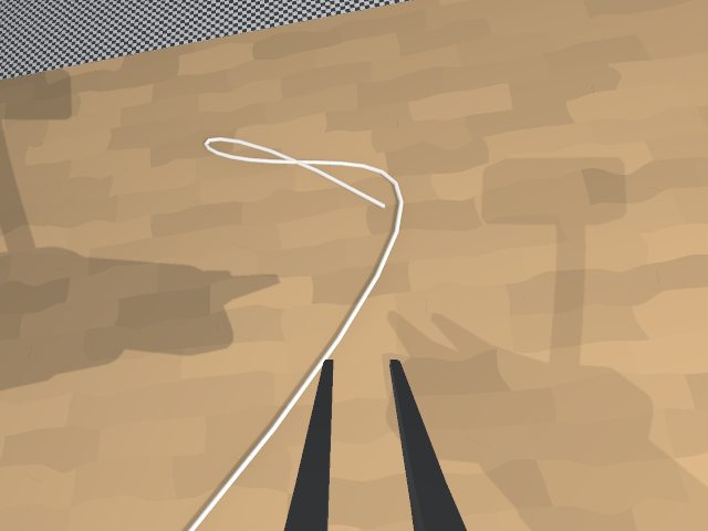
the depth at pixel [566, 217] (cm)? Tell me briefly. Roughly 26.3 cm from the viewpoint.
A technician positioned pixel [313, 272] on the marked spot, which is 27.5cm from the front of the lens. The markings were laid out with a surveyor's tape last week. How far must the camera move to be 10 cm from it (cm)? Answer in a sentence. That comes to 17.5 cm.
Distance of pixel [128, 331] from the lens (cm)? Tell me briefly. 28.1 cm.
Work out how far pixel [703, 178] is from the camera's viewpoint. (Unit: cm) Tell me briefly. Depth: 25.8 cm.
